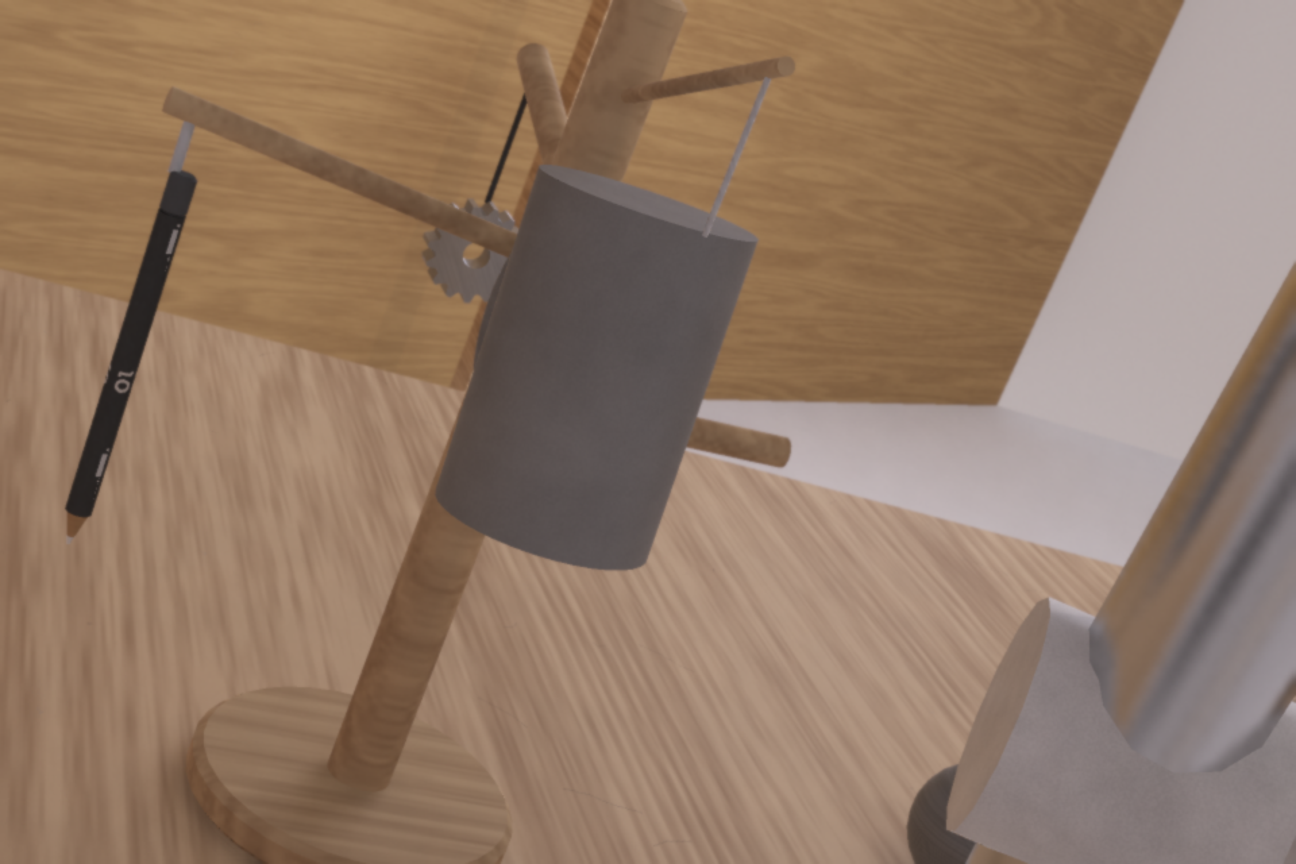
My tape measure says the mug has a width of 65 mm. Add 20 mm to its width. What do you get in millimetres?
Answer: 85 mm
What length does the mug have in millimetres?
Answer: 106 mm
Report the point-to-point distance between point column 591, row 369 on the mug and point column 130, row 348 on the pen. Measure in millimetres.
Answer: 154 mm
